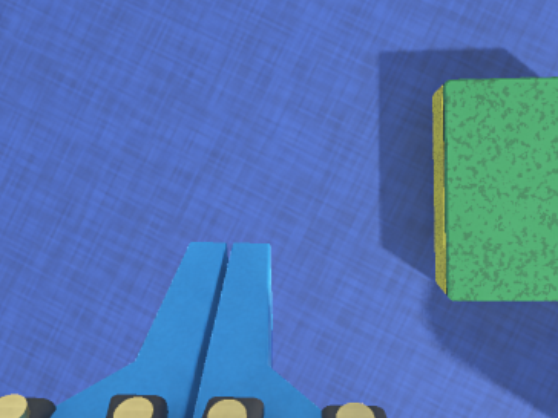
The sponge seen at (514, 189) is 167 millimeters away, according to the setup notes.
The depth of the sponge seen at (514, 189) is 167 millimeters.
